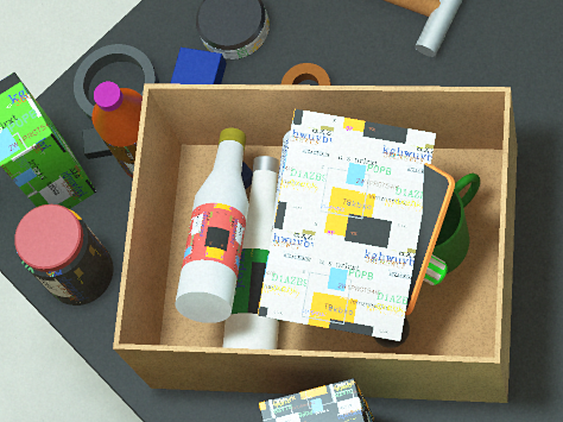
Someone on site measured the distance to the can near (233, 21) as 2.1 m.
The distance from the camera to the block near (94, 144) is 2.09 m.
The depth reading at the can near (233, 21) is 2.1 m.
